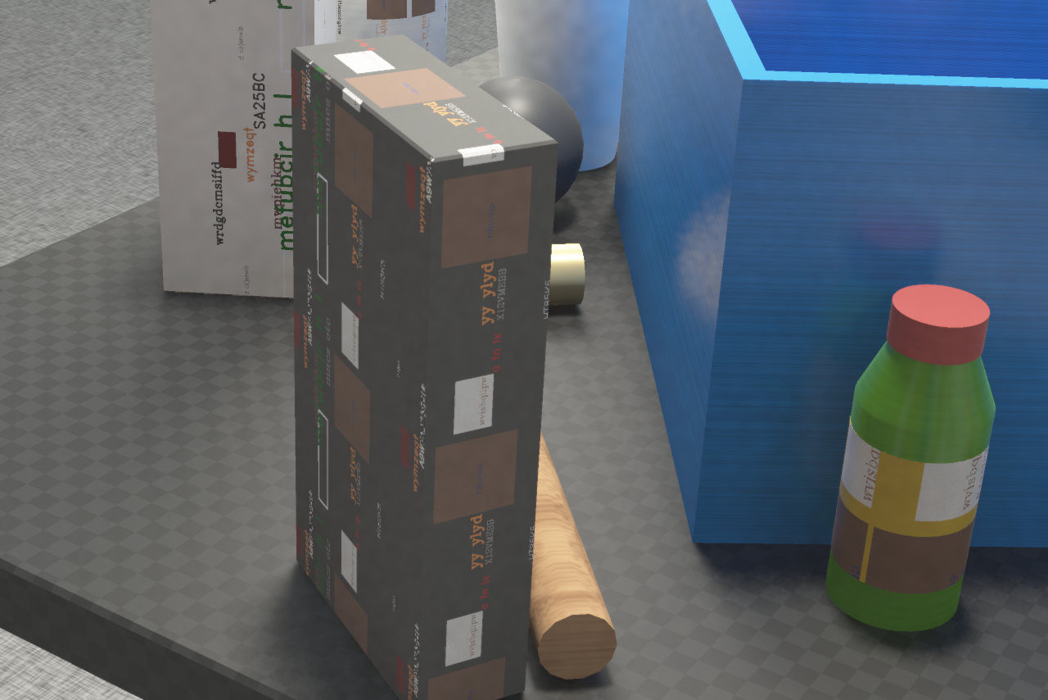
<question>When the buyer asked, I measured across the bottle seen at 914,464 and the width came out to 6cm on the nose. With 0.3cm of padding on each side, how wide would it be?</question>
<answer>That comes to 6.6cm.</answer>
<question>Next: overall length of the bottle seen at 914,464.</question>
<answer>It's 15.7cm long.</answer>
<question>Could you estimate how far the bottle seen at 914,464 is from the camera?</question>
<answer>The depth is 78.6cm.</answer>
